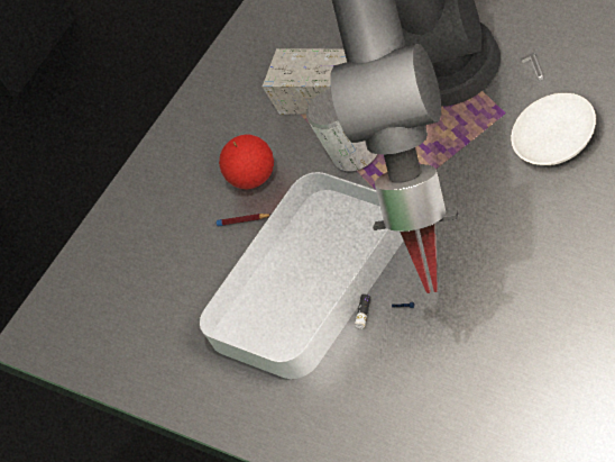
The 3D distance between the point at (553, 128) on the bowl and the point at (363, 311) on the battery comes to 38 cm.
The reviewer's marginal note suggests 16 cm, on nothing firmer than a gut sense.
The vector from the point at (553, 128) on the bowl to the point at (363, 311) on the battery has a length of 38 cm.
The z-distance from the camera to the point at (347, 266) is 542 cm.
